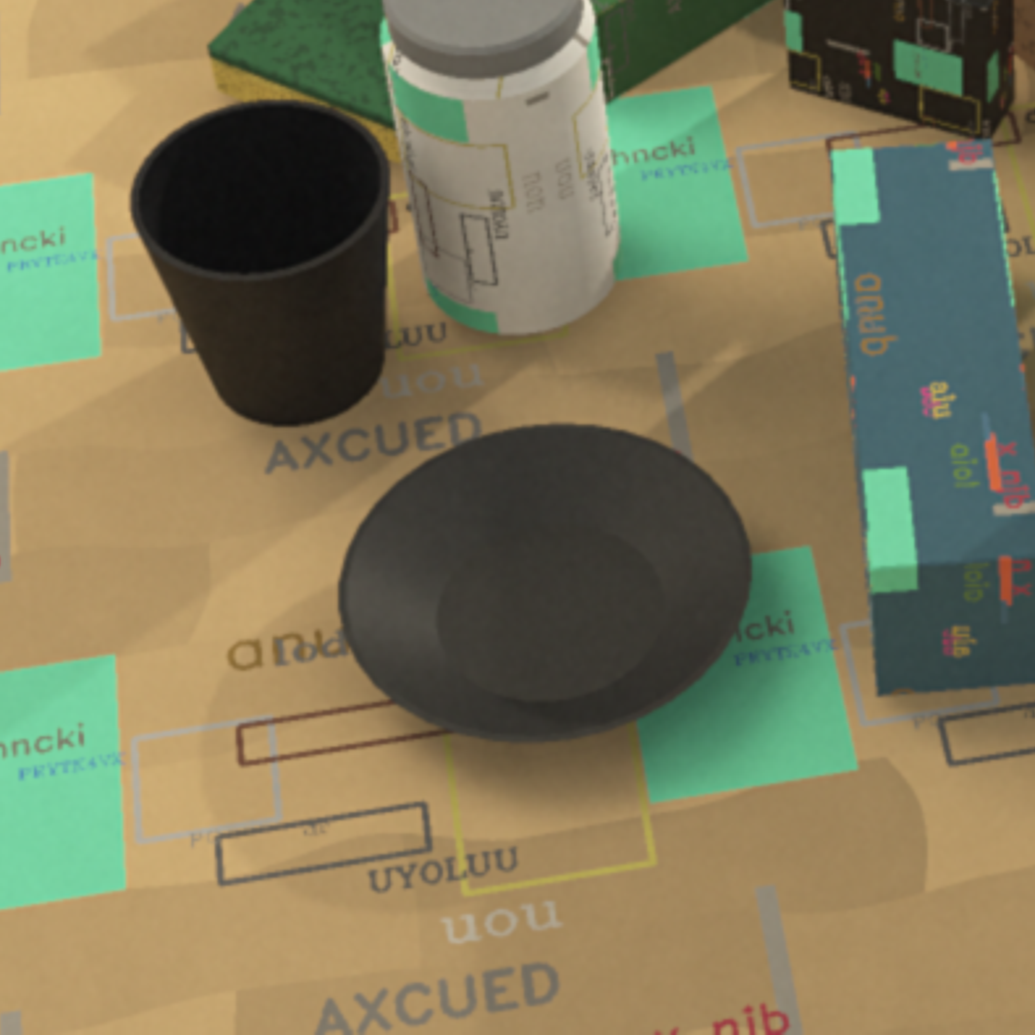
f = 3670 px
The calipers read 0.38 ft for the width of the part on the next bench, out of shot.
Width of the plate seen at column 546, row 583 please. 0.5 ft
